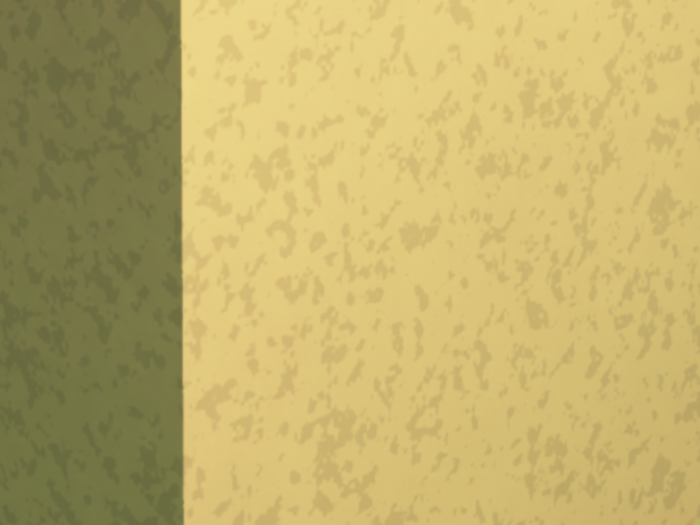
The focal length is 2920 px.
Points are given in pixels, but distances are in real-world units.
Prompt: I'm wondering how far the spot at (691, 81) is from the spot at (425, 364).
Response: 8.6 cm

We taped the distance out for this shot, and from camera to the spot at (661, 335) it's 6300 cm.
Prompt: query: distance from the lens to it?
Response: It looks closer to 57.1 cm, so I'd double-check that 6300 cm.

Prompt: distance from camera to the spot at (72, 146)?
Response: 47.9 cm

